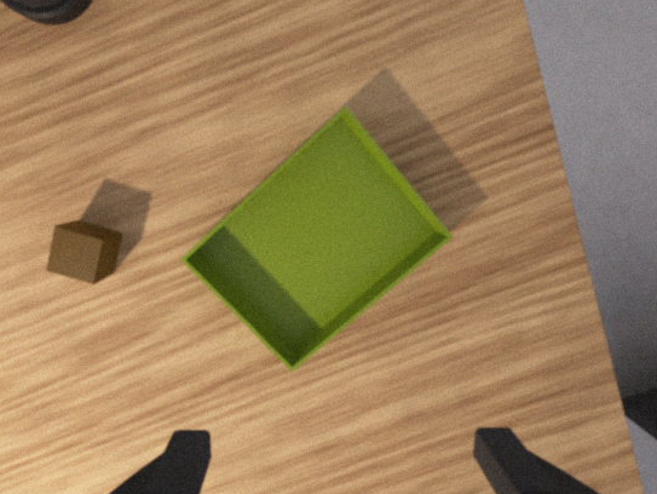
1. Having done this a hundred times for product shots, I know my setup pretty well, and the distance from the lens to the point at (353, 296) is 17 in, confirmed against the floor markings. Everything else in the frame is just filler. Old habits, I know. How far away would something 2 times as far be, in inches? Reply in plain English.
That would be 34 in.
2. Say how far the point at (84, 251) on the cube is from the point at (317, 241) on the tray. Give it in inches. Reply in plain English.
It comes to 8.4 in.
